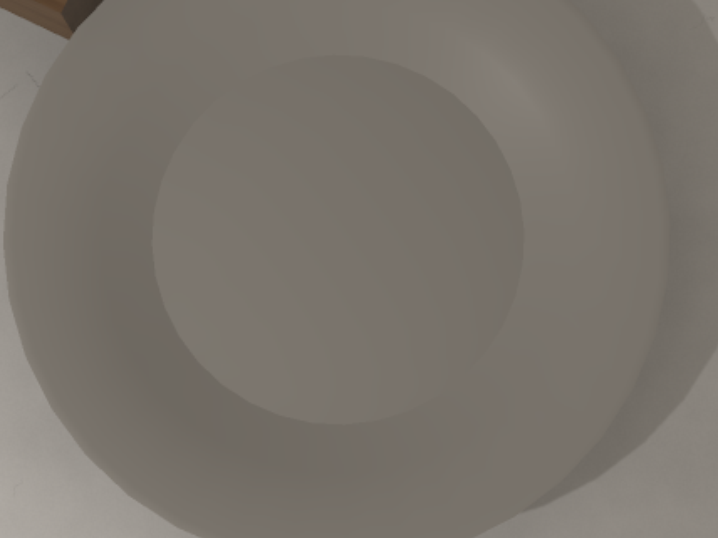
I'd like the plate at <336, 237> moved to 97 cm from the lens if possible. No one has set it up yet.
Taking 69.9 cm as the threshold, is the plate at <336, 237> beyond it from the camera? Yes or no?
Yes.
